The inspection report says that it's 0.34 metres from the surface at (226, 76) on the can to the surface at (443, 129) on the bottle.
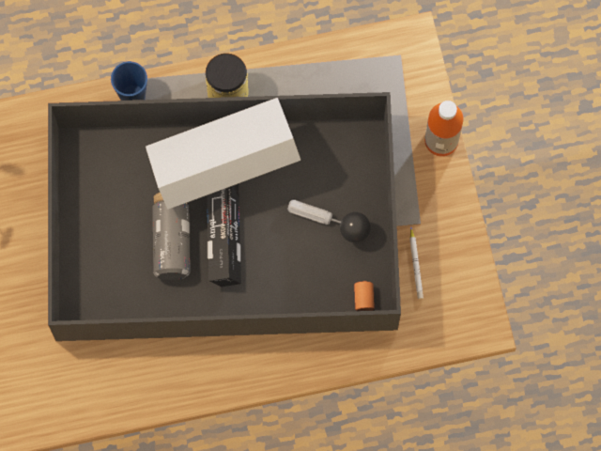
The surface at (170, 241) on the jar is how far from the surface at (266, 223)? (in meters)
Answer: I get 0.16 metres.
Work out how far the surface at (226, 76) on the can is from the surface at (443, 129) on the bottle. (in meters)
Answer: I get 0.34 metres.
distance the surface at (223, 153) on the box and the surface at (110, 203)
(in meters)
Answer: Straight line: 0.22 metres.
